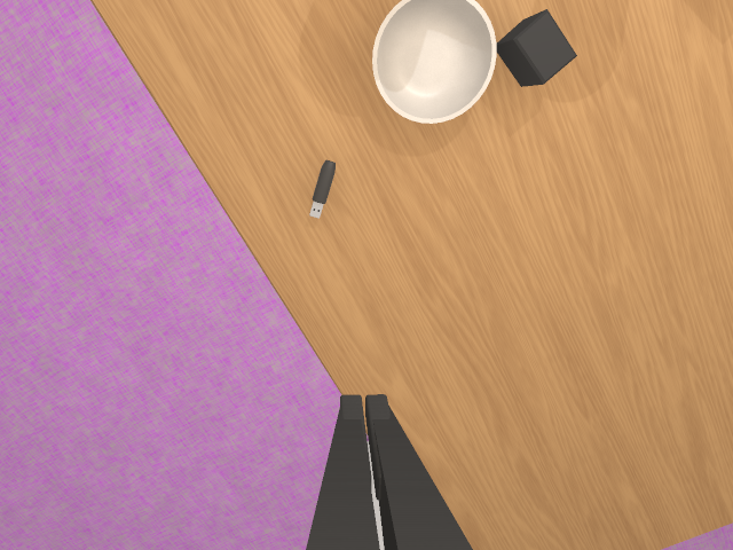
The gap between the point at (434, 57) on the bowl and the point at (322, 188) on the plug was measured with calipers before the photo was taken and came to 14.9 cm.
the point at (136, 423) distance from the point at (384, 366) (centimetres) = 134
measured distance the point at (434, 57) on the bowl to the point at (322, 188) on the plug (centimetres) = 14.9
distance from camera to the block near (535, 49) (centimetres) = 37.9
